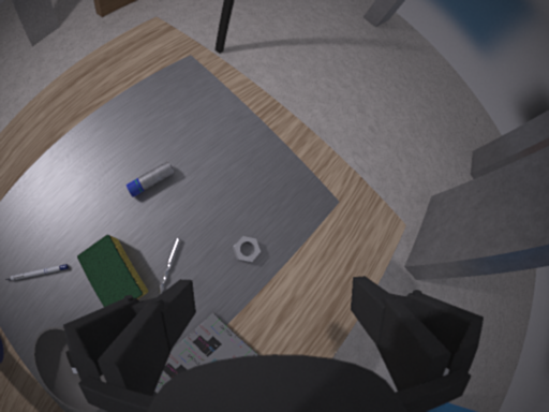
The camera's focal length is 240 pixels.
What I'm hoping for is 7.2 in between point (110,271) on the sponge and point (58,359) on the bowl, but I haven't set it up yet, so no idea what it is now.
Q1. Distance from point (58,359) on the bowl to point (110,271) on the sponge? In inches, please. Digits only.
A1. 7.6

